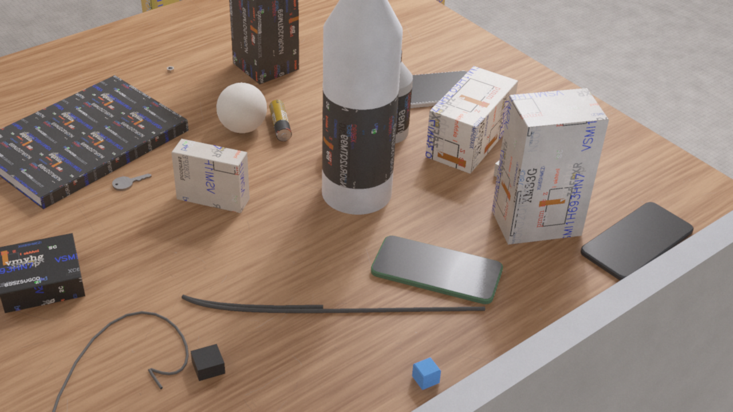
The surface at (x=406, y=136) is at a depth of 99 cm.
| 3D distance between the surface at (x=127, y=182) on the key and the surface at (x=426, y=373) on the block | 35.4 cm |
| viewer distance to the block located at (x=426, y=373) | 73.6 cm |
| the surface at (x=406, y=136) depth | 99 cm |
